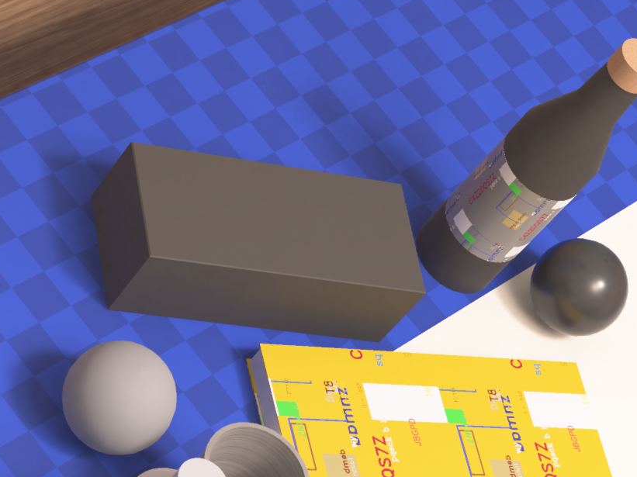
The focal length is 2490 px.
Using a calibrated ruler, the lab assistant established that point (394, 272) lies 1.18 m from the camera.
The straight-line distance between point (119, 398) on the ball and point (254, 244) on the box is 0.12 m.
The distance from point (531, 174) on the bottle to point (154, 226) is 0.19 m.
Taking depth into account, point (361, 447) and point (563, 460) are 0.12 m apart.
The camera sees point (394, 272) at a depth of 1.18 m.
